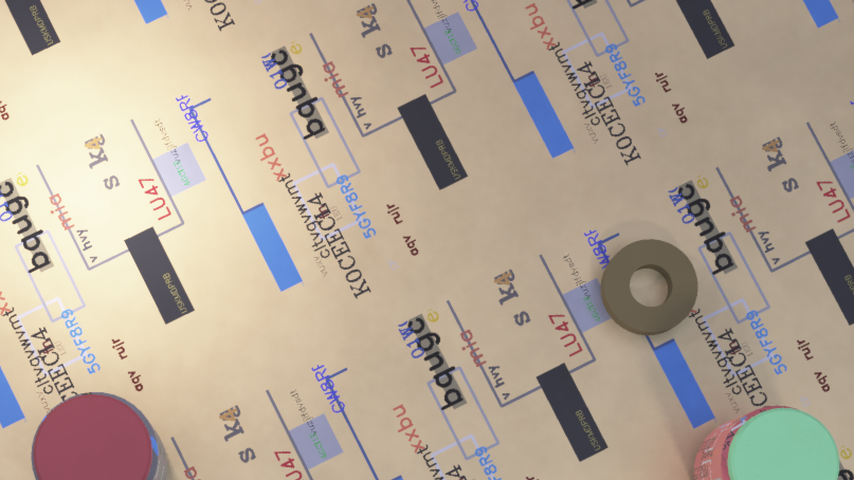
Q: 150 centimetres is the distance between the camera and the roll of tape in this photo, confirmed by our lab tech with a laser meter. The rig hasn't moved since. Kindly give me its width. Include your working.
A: Depth ≈ 150.0 cm (your figure)
Endpoints: (615, 321), (683, 253)
Size in the image = √((683 - 615)² + (321 - 253)²) = 96 px
Focal length ≈ 2150 px
Real size = depth × size in the image / focal length = 150.0 × 96 / 2150 = 6.7 cm
